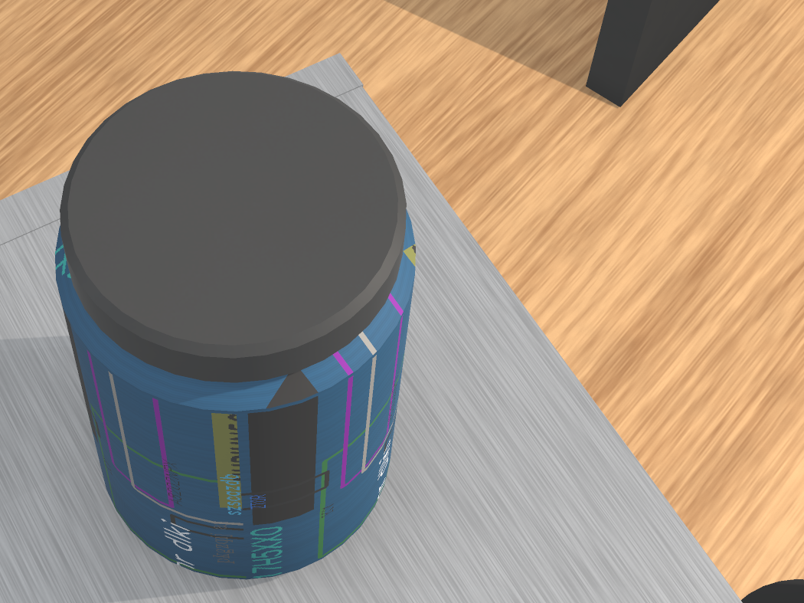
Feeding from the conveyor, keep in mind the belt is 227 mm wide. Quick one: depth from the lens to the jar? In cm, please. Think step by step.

Actual size ~ 8.0 cm
Opposite edges: (75, 361), (412, 286)
Apparent size = sqrt((412 - 75)**2 + (361 - 286)**2) = 345 px
Focal length ~ 1560 px
Distance from the camera = focal length * actual size / apparent size = 1560 * 8.0 / 345 = 36.2 cm
